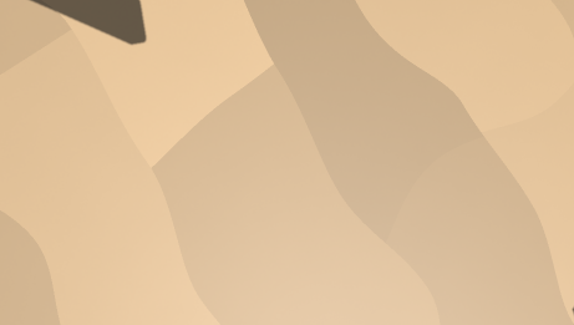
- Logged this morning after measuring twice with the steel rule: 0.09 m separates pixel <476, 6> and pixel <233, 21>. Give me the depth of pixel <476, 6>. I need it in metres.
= 0.24
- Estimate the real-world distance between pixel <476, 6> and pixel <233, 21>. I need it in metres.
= 0.09
